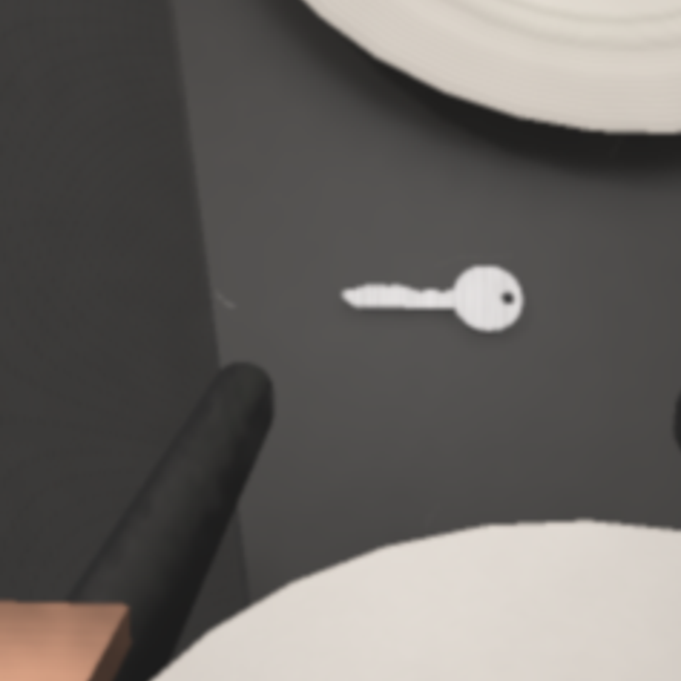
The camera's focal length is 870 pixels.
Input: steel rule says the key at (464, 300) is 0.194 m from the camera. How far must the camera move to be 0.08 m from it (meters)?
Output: 0.114 m
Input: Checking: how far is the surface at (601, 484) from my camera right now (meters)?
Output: ~0.182 m
